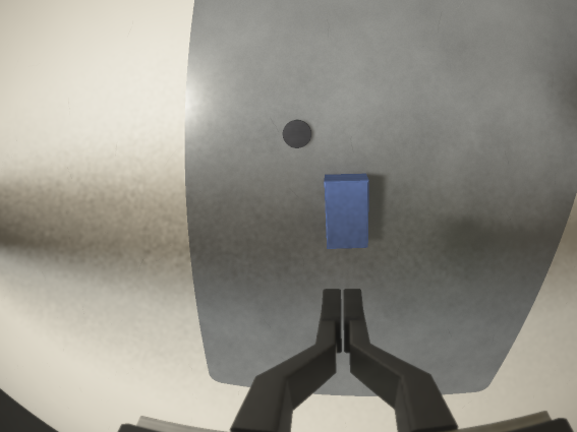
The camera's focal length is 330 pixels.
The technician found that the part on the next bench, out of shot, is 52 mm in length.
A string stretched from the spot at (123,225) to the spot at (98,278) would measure 73 mm.
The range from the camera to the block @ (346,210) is 205 mm.
